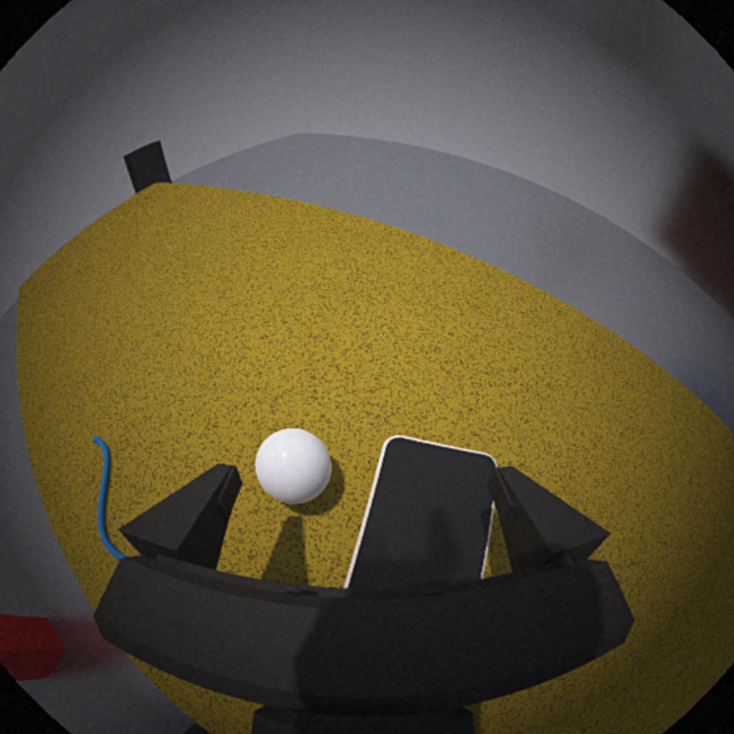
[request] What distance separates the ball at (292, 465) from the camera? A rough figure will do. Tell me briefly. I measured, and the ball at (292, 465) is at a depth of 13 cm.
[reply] Depth: 13 cm.
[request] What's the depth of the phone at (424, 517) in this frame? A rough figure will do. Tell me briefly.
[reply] Depth: 15 cm.
